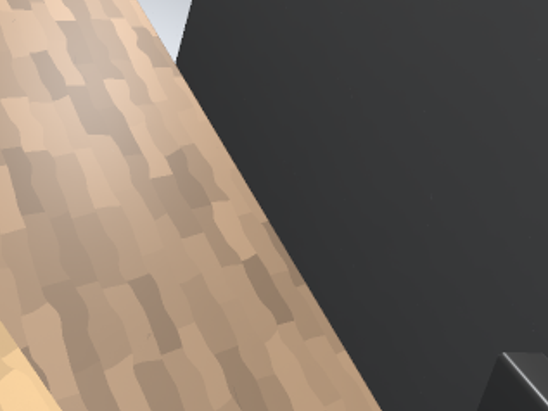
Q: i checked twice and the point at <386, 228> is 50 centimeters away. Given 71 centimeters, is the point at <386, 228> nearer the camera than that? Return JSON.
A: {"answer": true}
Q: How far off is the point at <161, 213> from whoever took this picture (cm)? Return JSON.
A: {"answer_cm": 27.5}
